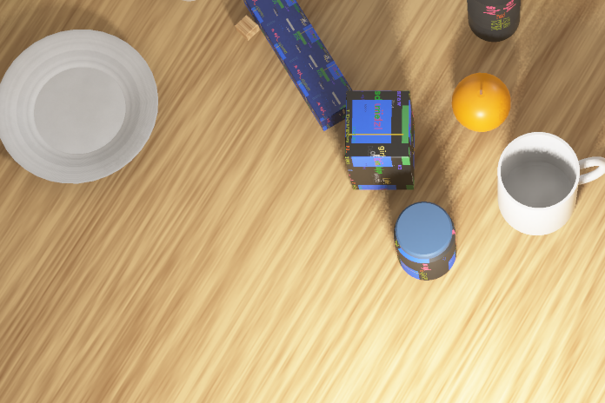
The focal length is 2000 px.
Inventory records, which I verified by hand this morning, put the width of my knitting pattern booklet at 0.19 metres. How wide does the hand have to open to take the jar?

Roughly 0.06 metres

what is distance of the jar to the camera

Roughly 2.11 metres

